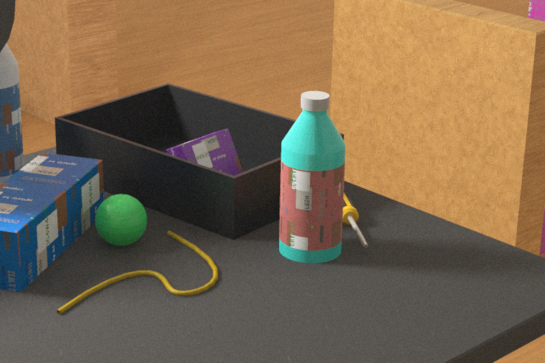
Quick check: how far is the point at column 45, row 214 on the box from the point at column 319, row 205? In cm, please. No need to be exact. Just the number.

29

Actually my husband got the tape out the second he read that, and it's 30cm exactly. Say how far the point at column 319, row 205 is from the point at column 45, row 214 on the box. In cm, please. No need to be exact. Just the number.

30

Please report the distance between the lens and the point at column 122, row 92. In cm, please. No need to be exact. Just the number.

430

